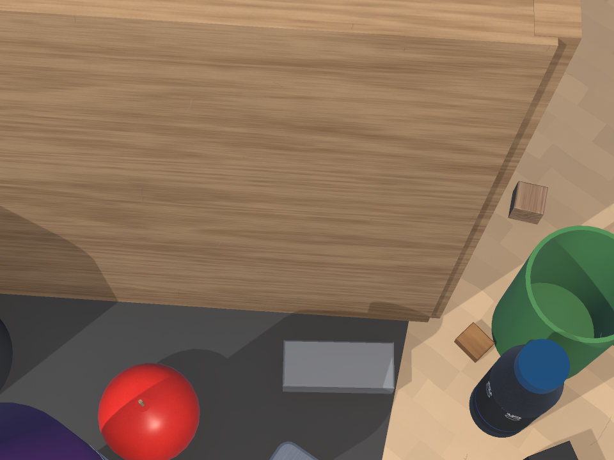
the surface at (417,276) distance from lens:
24.5 inches
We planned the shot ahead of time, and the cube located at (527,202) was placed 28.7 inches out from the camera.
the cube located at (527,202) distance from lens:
28.7 inches
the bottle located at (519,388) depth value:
23.2 inches
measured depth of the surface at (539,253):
25.2 inches
